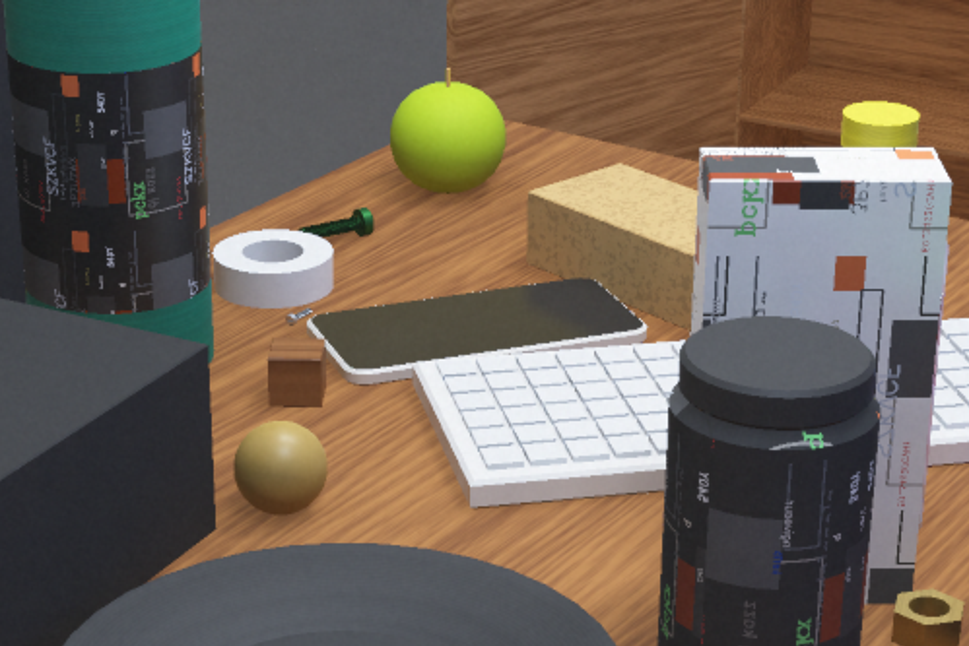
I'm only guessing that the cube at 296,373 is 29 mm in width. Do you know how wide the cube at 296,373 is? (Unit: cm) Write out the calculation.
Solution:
Distance from the camera ≈ 115.6 cm
Edges: (268, 372), (325, 372)
Apparent size = 325 − 268 = 57 px
Focal length ≈ 2510 px
Actual size = distance from the camera × apparent size / focal length = 115.6 × 57 / 2510 = 2.6 cm
